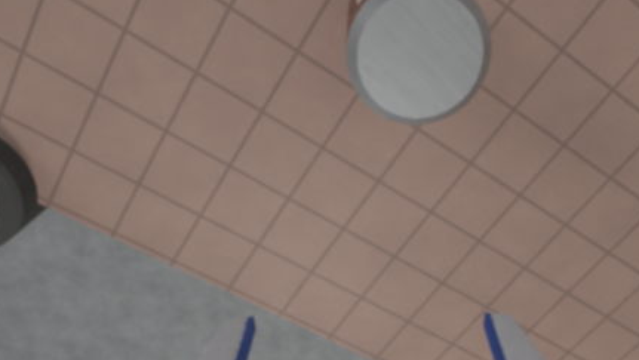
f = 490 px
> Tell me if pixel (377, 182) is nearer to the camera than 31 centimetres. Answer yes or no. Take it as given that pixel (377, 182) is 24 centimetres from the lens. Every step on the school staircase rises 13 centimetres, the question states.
yes
